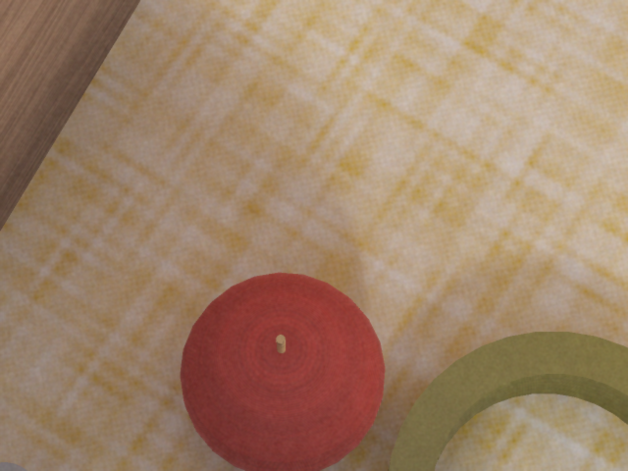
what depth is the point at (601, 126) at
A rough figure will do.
Roughly 56 centimeters.
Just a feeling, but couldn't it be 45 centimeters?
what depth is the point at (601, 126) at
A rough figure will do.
Roughly 56 centimeters.
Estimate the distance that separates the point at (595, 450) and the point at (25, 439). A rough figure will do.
Roughly 18 centimeters.
